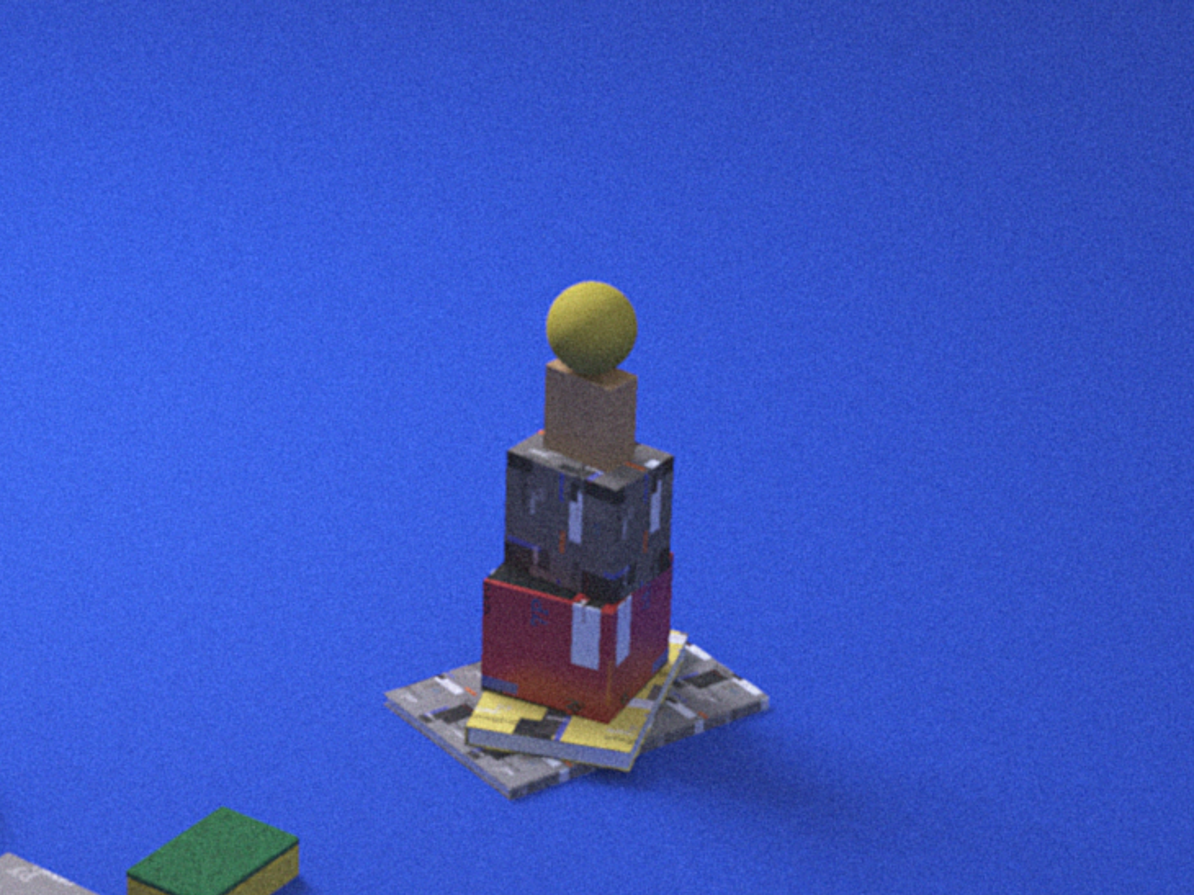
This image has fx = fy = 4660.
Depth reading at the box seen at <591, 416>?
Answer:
about 3.38 meters
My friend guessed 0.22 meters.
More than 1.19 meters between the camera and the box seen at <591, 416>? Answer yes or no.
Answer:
yes
